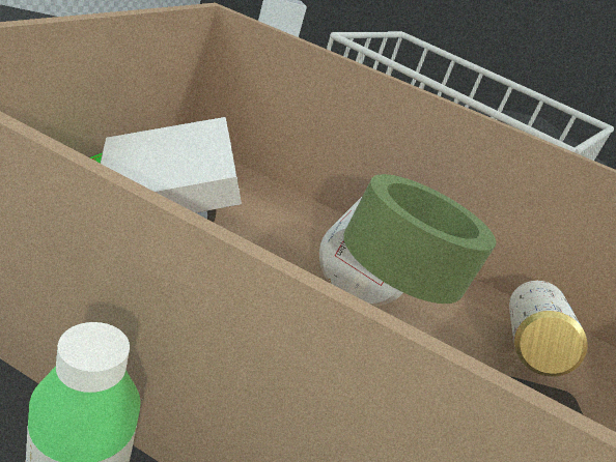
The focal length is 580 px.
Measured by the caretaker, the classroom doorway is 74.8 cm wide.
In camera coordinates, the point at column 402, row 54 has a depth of 316.9 cm.
